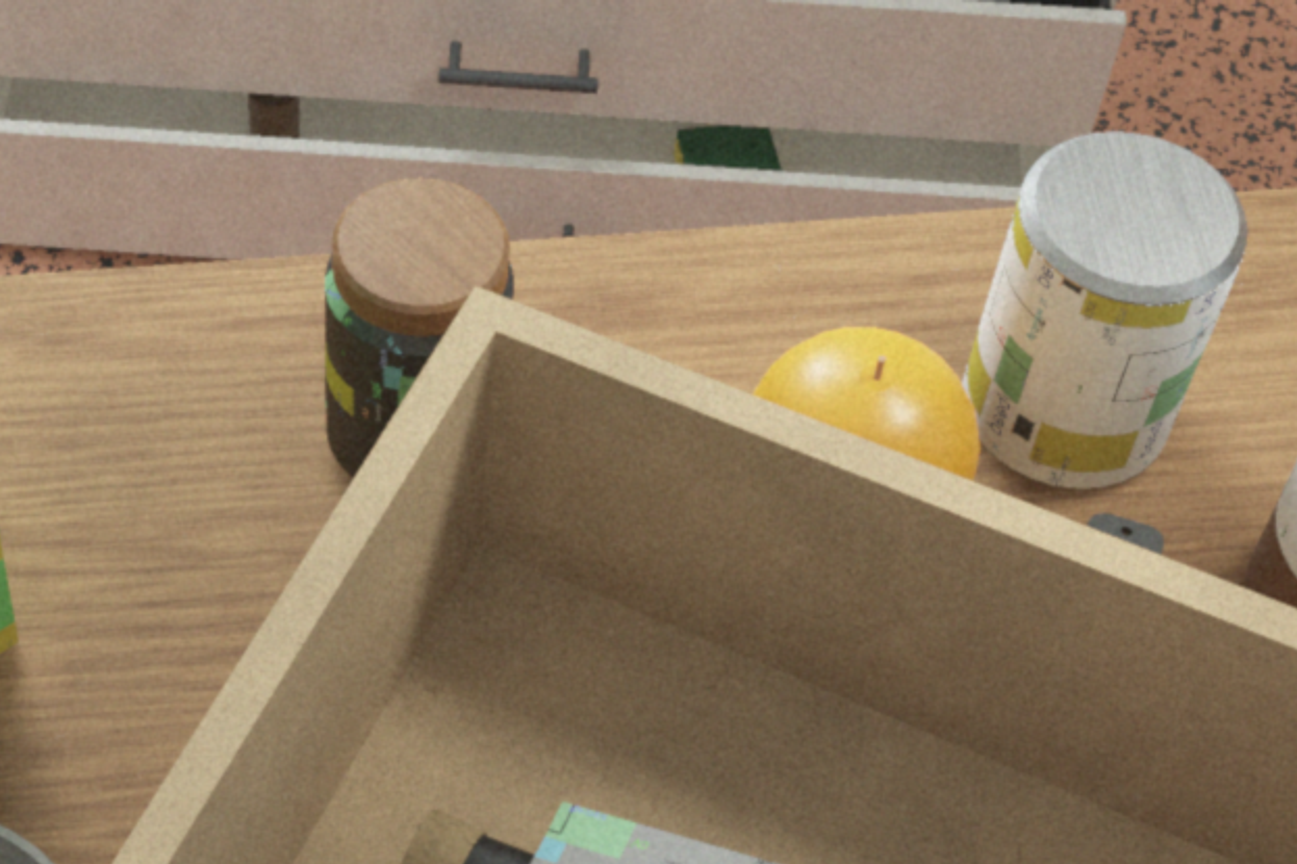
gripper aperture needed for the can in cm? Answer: Looks like 7.1 cm.
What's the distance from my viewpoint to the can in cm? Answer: About 86.8 cm.
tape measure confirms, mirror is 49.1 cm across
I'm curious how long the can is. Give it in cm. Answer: around 12.5 cm
